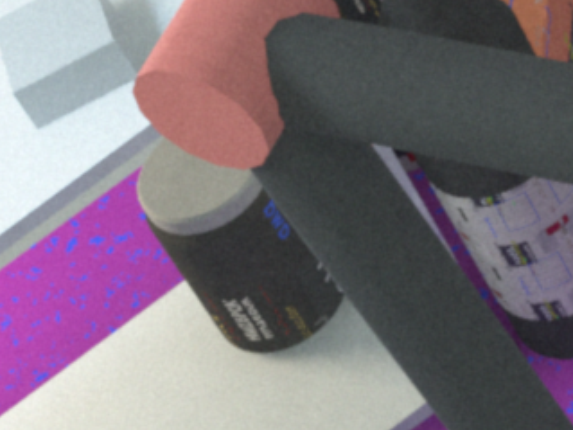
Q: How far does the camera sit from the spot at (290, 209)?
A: ~1.44 m.
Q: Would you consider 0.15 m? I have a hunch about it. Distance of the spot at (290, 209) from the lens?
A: ~1.44 m.
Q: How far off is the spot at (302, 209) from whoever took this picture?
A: ~1.43 m.
